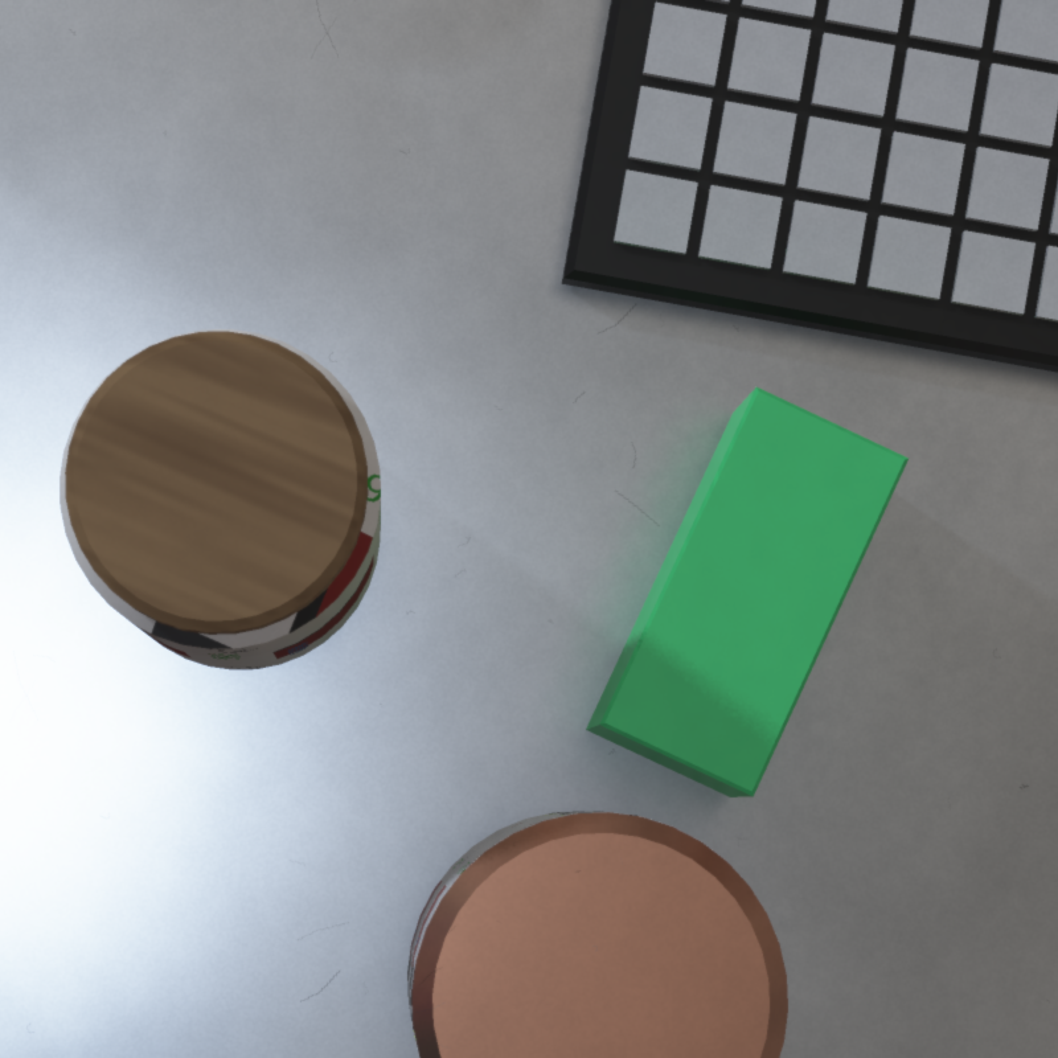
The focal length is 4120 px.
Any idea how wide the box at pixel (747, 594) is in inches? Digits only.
1.5
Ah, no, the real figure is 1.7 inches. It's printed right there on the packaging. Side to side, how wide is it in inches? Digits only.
1.7
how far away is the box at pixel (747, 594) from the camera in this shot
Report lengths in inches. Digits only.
39.6
